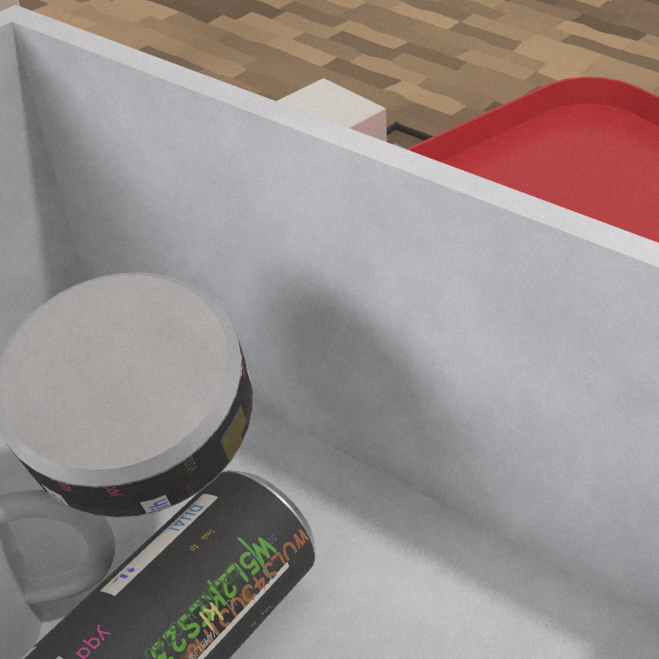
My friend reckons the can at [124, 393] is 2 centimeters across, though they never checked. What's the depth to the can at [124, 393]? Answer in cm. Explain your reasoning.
Physical span: about 8.2 cm
Edges: (13, 451), (237, 339)
Span in pixels = sqrt((237 - 13)^2 + (451 - 339)^2) = 250 px
Focal length: about 1050 px
Distance from the camera = focal length * physical span / span in pixels = 1050 * 8.2 / 250 = 34.4 cm
